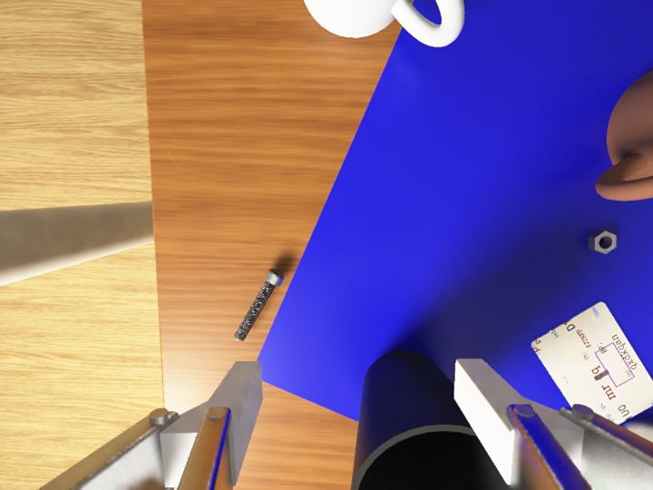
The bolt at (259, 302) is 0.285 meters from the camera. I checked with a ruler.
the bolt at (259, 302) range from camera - 0.285 meters
